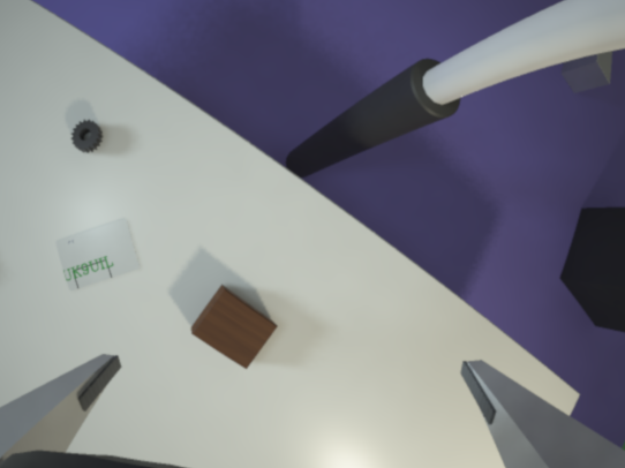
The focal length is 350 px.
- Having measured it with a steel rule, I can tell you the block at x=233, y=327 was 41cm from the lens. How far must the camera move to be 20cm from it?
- 21cm
